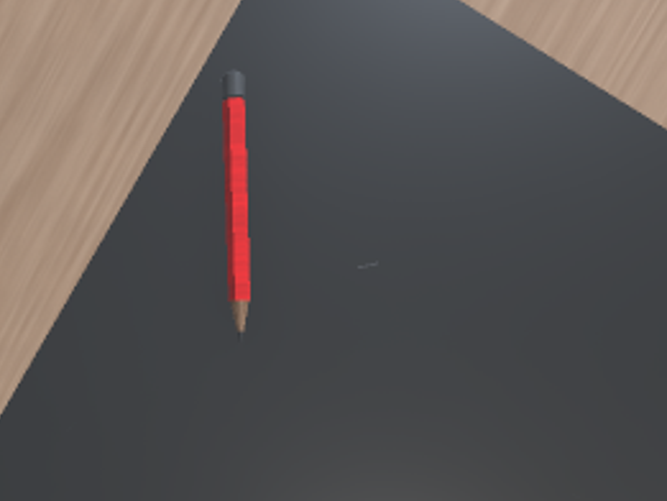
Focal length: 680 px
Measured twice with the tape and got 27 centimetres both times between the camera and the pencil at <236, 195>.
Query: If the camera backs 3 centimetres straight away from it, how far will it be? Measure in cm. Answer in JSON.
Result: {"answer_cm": 30}
